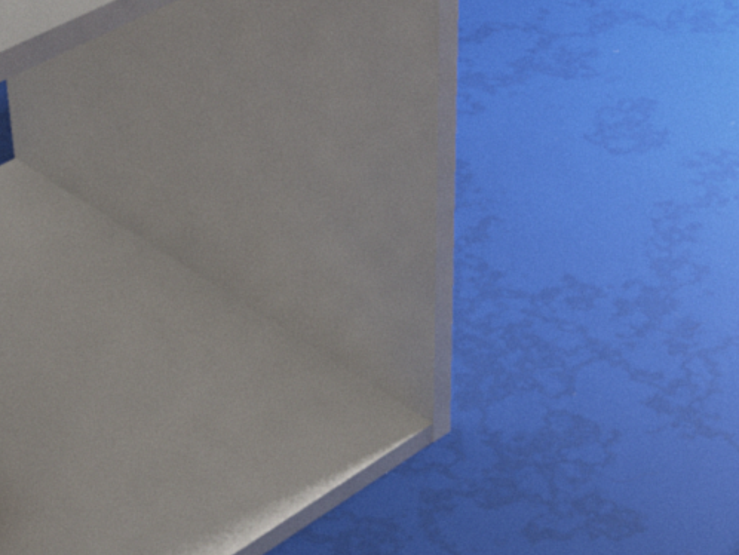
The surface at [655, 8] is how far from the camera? 146.3 centimetres
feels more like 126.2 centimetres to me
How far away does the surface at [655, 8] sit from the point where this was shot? 146.3 centimetres
